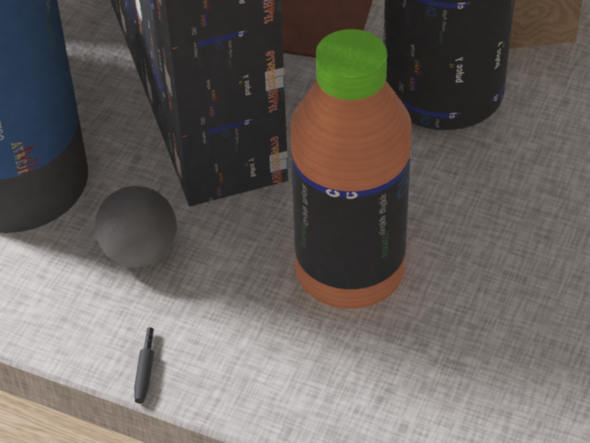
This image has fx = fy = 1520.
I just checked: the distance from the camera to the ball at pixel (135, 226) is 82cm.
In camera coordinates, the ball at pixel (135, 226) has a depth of 82cm.
